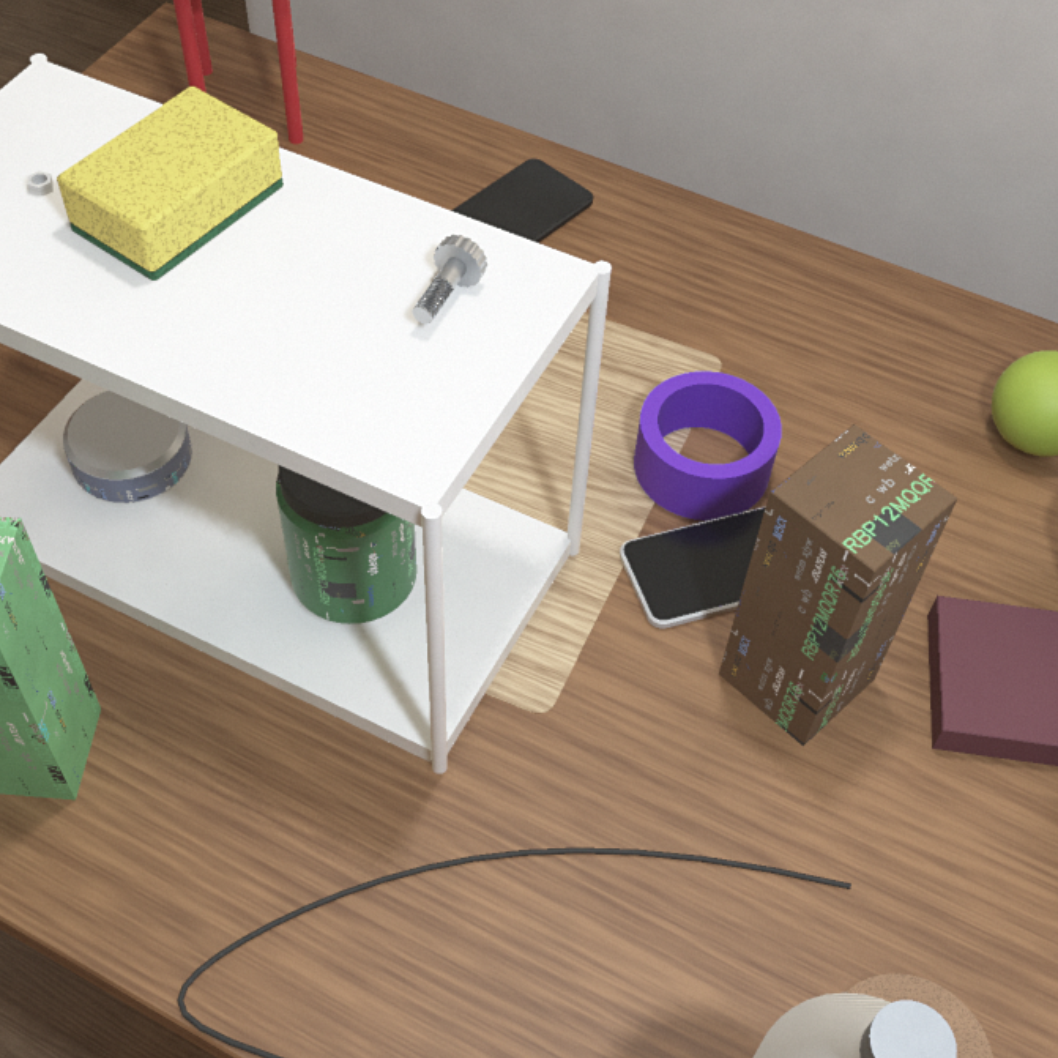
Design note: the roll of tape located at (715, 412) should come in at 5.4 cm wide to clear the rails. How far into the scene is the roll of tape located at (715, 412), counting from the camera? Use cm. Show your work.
Actual span ~ 9.6 cm
Endpoints: (639, 429), (773, 462)
Span in the image = sqrt((773 - 639)**2 + (462 - 429)**2) = 138 px
Focal length ~ 1410 px
Distance = focal length * actual span / span in the image = 1410 * 9.6 / 138 = 98.1 cm
